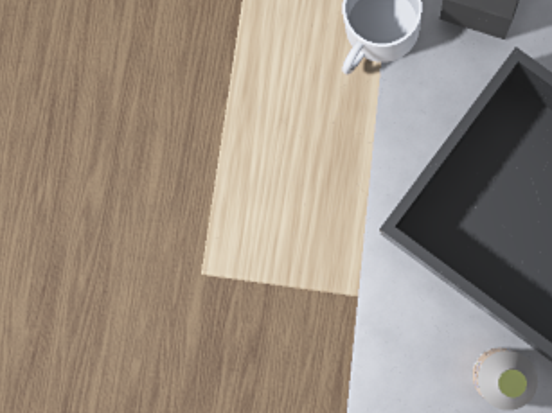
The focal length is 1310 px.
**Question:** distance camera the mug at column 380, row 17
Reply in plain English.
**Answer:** About 1.61 metres.

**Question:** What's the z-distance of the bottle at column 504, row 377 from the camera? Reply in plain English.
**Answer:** Close to 1.39 metres.

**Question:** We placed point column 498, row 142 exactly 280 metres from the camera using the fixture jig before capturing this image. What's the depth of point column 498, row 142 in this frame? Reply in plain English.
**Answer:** I think there's been a mix-up: it looks like 1.58 metres, not 280 metres.

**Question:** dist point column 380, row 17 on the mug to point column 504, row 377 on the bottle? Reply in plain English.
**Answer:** Close to 0.49 metres.

